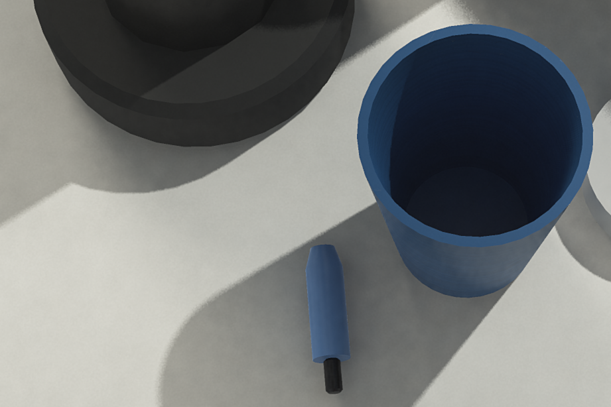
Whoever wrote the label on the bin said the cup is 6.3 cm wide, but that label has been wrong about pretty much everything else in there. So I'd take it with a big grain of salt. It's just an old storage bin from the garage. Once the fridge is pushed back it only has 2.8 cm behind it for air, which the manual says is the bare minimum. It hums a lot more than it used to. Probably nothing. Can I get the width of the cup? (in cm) Approx. 6.6 cm.
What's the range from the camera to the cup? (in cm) Approx. 62.6 cm.
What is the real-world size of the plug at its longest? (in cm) Approx. 4.8 cm.
